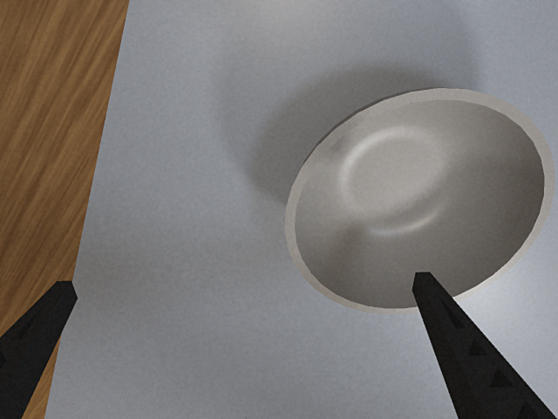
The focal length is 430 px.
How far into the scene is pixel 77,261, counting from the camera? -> 0.172 m or so.
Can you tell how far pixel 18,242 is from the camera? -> Close to 0.166 m.
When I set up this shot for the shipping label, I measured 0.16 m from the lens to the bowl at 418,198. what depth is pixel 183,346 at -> That's 0.205 m.
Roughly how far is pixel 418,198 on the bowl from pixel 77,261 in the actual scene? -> 0.137 m
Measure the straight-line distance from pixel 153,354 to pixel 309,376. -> It comes to 0.078 m.
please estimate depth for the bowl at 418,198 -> It's 0.16 m away.
